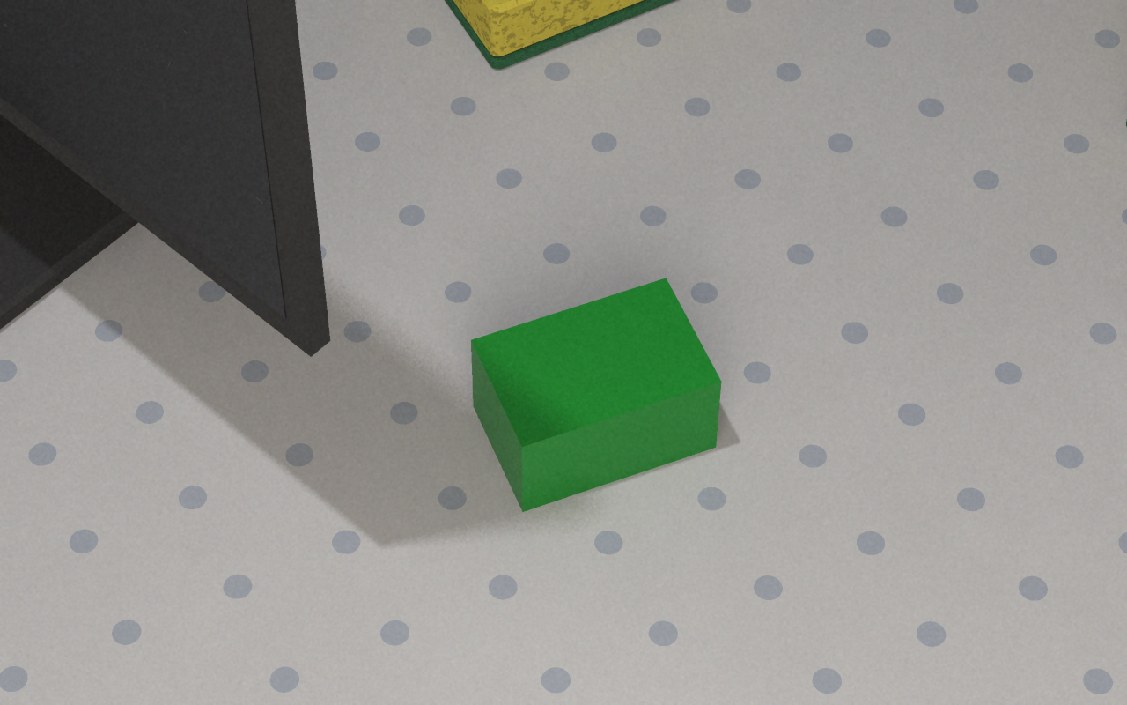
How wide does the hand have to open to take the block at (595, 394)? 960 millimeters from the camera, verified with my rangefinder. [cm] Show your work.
Distance ≈ 96.0 cm (your figure)
Edges: (485, 430), (707, 355)
Apparent size = √((707 − 485)² + (430 − 355)²) = 234 px
Focal length ≈ 2830 px
Real size = distance × apparent size ÷ focal length = 96.0 × 234 ÷ 2830 = 7.9 cm
